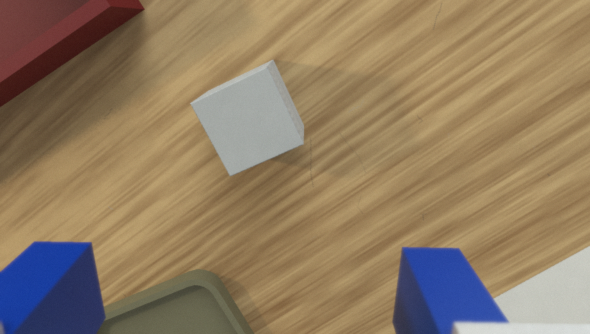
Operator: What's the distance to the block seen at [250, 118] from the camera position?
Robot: 180 mm
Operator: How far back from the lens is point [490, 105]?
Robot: 212 mm
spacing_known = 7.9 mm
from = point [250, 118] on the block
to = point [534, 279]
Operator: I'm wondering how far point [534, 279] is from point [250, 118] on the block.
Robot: About 1058 mm, going by the photo. Is 7.9 mm a typo?
